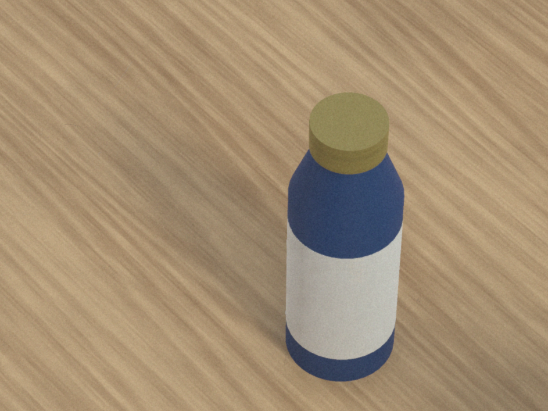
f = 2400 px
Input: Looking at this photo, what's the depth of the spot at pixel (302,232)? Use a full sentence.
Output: Along the camera's viewing axis, the spot at pixel (302,232) is 92.2 centimeters out.
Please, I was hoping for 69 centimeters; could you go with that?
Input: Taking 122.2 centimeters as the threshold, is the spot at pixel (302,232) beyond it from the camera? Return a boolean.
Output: False
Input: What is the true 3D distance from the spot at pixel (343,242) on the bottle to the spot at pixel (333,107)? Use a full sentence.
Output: From the spot at pixel (343,242) on the bottle to the spot at pixel (333,107) it is 5.3 centimeters.
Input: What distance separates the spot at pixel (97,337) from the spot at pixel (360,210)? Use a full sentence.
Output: The spot at pixel (97,337) and the spot at pixel (360,210) are 14.8 centimeters apart.
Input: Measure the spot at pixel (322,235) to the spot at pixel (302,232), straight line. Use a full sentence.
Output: Between the spot at pixel (322,235) and the spot at pixel (302,232), the distance is 1.1 centimeters.
